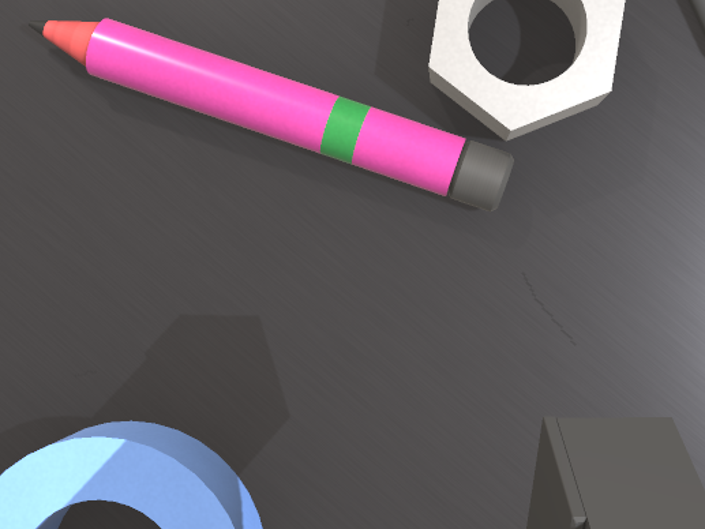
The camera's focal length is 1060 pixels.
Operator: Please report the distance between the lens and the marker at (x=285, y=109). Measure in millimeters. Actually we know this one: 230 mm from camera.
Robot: 230 mm
